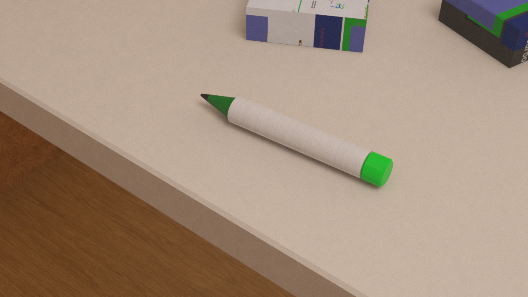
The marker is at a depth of 0.383 m.
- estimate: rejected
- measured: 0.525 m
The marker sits 0.525 m from the camera.
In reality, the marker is 0.02 m wide.
